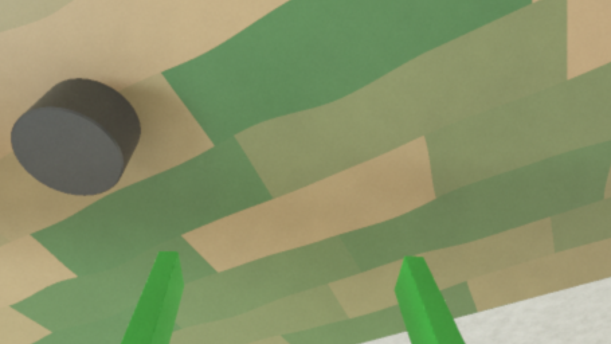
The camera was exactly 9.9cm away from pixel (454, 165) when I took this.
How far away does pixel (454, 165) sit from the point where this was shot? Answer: 9.9cm
